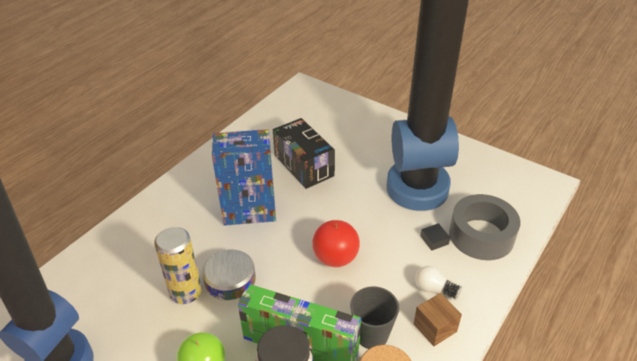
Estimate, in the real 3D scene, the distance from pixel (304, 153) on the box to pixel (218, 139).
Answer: 188mm.
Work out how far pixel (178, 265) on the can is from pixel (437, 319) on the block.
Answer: 395mm.
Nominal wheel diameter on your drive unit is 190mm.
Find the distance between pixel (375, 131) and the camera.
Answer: 1284mm.
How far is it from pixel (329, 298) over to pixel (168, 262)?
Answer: 264mm.
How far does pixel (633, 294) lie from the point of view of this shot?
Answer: 1731mm.
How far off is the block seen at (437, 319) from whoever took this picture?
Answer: 877mm.
